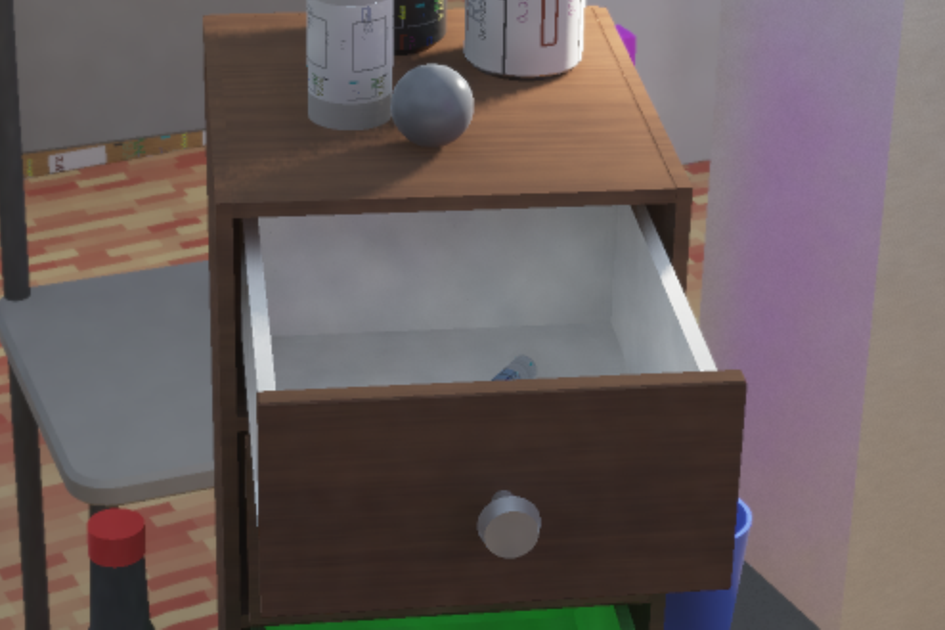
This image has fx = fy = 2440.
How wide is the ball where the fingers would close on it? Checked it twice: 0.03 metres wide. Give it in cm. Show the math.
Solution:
Actual size = 3.0 cm (as stated)
So the width is 3.0 cm.
